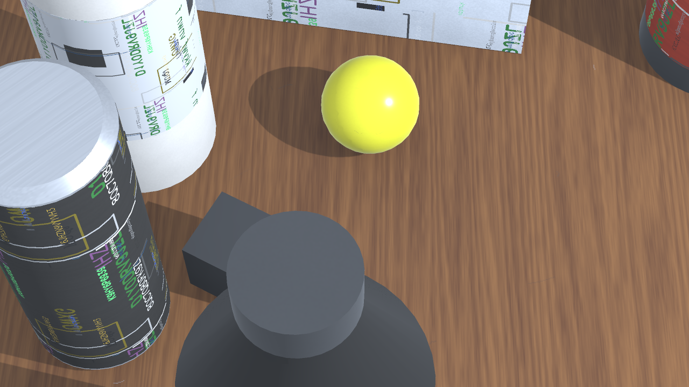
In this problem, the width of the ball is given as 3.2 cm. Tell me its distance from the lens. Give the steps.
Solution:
Actual span ≈ 3.2 cm (from the question)
Edges: (321, 104), (419, 104)
Span in pixels = 419 - 321 = 98 px
Focal length ≈ 1310 px
Distance from the camera = focal length * actual span / span in pixels = 1310 * 3.2 / 98 = 42.8 cm
